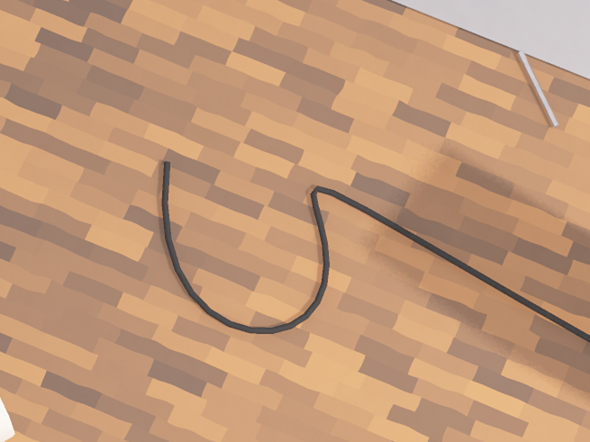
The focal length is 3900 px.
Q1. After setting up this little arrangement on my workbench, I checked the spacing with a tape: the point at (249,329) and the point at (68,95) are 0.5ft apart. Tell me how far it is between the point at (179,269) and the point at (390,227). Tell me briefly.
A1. I get 0.3ft.

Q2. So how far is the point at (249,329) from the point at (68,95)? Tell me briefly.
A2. According to the information above, 0.5ft.

